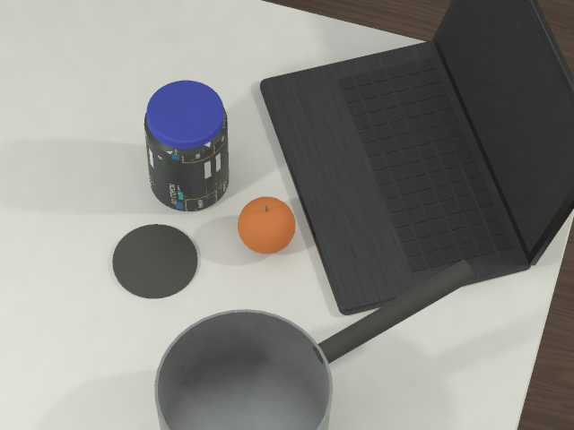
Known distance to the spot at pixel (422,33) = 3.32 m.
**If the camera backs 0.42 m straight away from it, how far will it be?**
That would be 3.74 m.

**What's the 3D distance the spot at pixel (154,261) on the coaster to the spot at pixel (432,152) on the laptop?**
It comes to 0.37 m.

